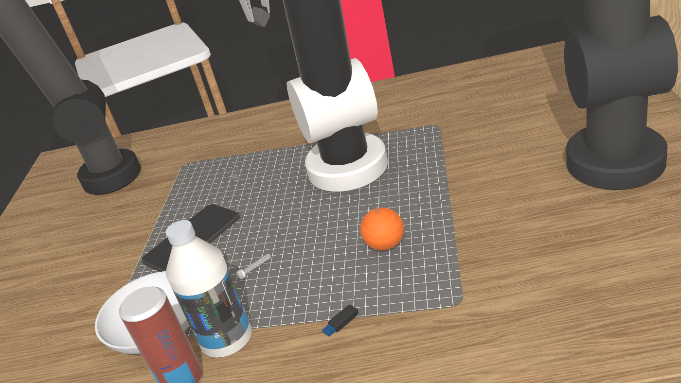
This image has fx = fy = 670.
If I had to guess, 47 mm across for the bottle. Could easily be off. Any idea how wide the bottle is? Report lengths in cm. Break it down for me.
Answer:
Distance from the camera ~ 77.9 cm
Edges: (177, 300), (230, 275)
Size in the image = sqrt((230 - 177)**2 + (300 - 275)**2) = 59 px
Actual size = distance from the camera * size in the image / focal length = 77.9 * 59 / 670 = 6.9 cm
